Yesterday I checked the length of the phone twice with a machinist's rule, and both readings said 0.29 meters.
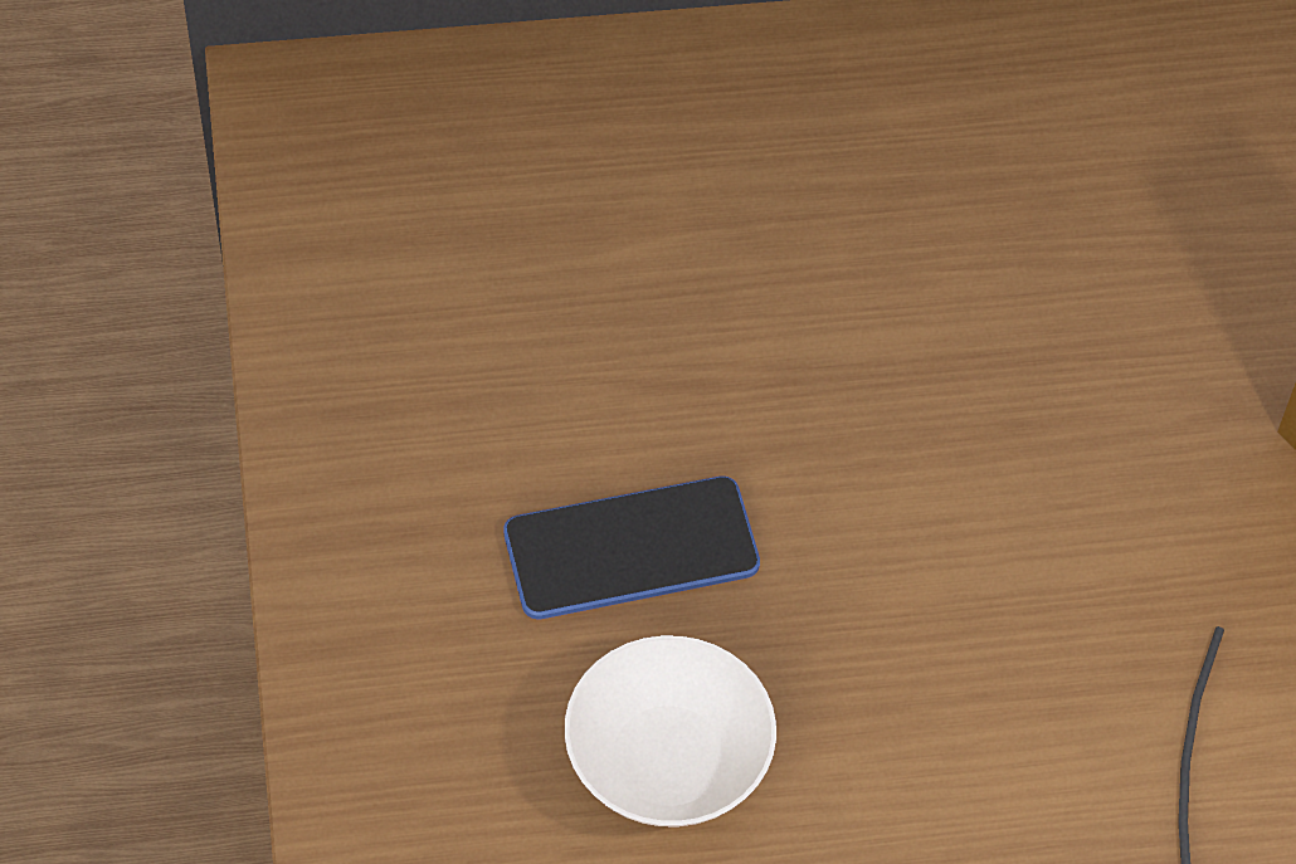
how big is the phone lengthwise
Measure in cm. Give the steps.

True size = 29.0 cm (as stated)
There's nothing to calculate: the length is 29.0 cm.
